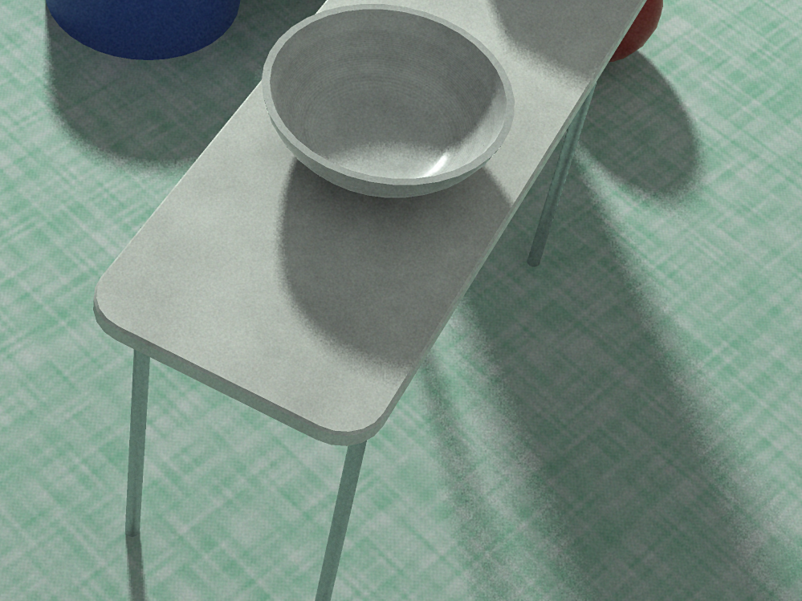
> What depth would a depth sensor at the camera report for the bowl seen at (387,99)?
27.2 inches.
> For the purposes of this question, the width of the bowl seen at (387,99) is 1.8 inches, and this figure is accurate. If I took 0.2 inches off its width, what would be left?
1.6 inches.
